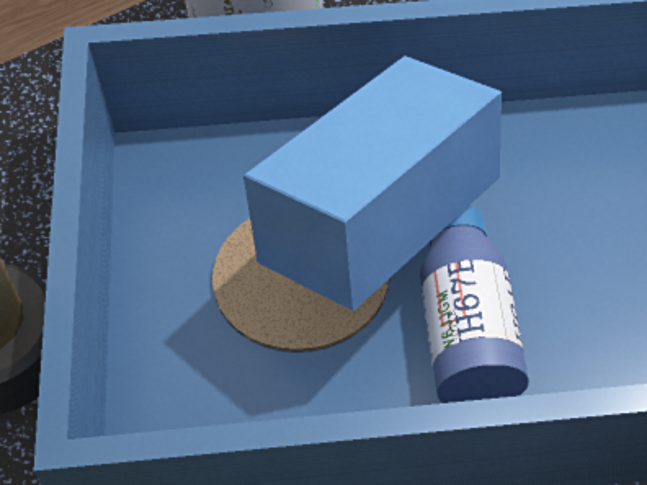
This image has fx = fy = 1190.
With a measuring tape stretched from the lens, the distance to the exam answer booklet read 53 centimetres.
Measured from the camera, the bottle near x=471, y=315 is 56.3 centimetres away.
